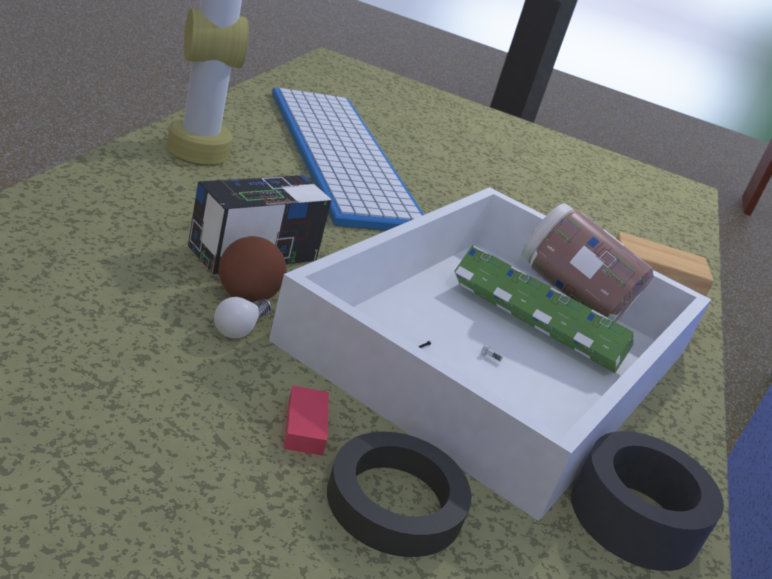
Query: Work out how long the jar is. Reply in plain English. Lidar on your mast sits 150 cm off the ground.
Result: Probably 13.1 cm.
